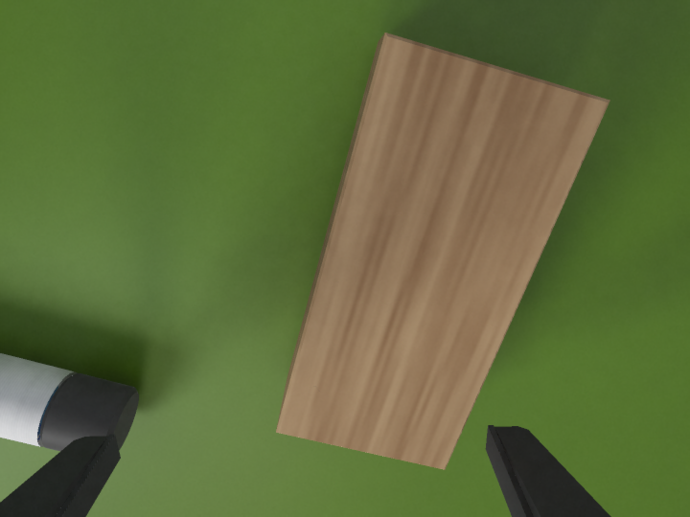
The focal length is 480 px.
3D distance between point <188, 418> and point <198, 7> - 9.2 centimeters.
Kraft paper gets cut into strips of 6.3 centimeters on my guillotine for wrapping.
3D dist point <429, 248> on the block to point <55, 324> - 8.7 centimeters.
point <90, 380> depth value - 10.7 centimeters.
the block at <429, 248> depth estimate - 8.1 centimeters.
